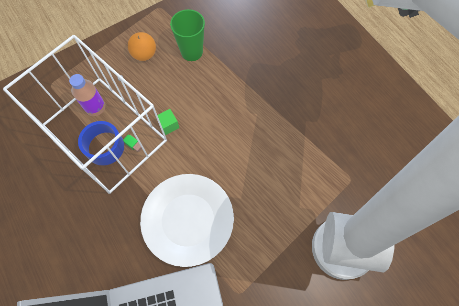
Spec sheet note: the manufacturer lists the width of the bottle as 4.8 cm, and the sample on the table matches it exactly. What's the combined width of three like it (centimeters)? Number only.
14.4

